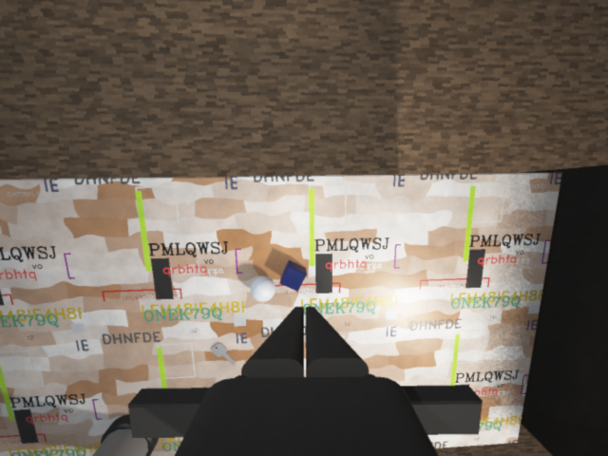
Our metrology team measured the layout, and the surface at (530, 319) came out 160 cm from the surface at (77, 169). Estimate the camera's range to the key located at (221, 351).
37.5 cm
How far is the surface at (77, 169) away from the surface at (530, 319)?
160 cm
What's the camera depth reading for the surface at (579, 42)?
100 cm
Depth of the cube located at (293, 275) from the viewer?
33 cm
